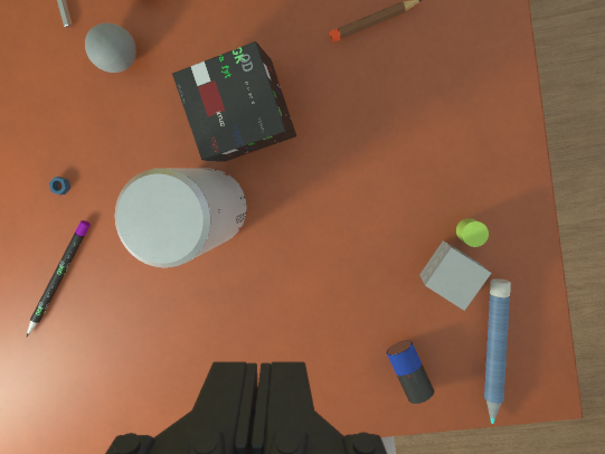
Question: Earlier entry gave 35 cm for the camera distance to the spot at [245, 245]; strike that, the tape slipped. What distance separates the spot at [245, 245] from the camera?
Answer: Roughly 44 cm.

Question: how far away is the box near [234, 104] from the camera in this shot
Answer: It's about 36 cm away.

